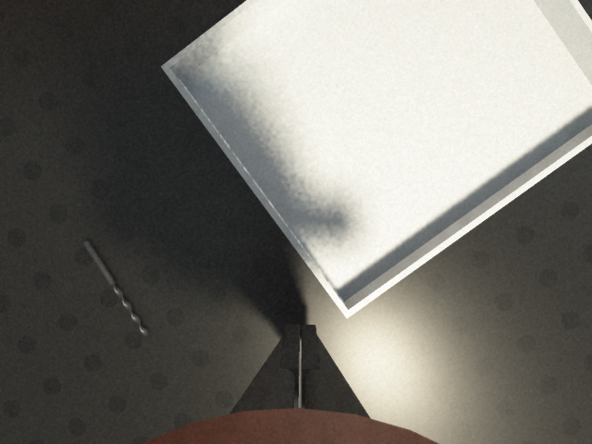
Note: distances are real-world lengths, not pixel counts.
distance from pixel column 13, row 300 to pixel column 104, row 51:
0.134 m
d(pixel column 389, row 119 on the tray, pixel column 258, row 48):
0.072 m
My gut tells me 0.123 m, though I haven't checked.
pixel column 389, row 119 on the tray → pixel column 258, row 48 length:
0.072 m
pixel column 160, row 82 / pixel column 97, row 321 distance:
0.125 m
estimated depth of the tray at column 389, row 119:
0.137 m
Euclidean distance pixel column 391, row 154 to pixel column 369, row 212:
0.03 m
